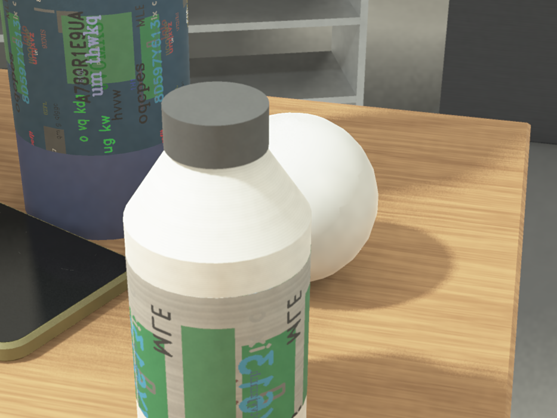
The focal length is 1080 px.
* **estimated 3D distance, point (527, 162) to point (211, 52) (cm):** 186.9
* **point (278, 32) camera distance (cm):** 245.7
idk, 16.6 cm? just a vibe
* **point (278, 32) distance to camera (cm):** 245.7
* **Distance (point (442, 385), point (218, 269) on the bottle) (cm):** 11.7
